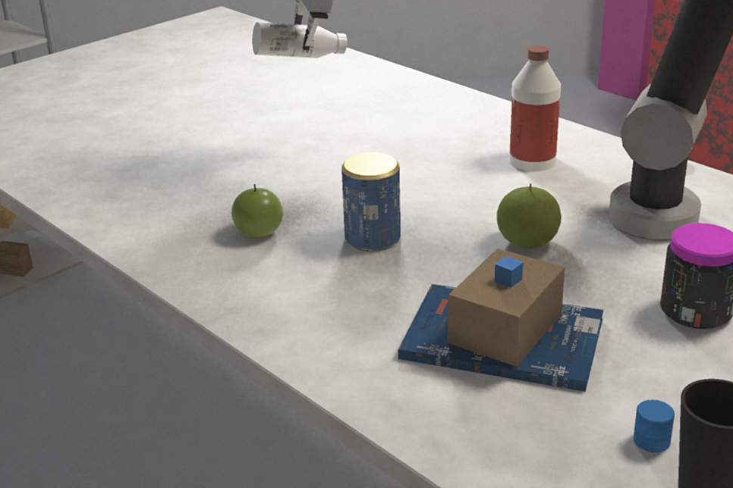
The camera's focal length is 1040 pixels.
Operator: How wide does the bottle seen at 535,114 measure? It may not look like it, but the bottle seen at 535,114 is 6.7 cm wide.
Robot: 6.7 cm
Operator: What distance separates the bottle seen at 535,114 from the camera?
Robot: around 148.4 cm
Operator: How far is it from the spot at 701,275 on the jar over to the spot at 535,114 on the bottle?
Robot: around 43.3 cm
